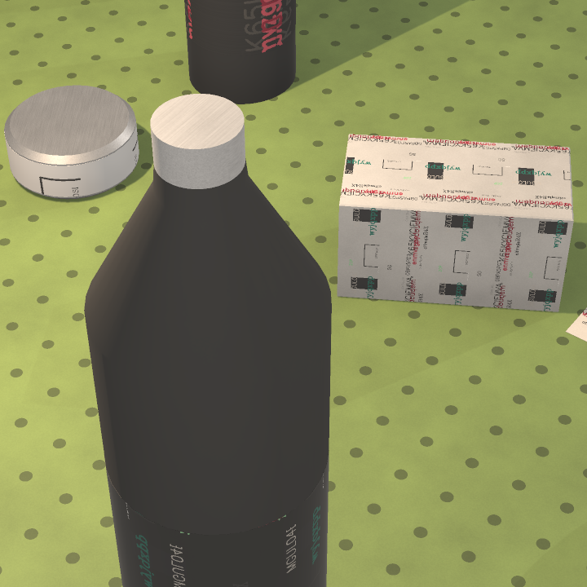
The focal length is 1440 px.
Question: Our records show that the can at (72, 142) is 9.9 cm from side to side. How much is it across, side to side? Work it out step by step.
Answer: True span ≈ 9.9 cm (from the question)
Answer: 9.9 cm
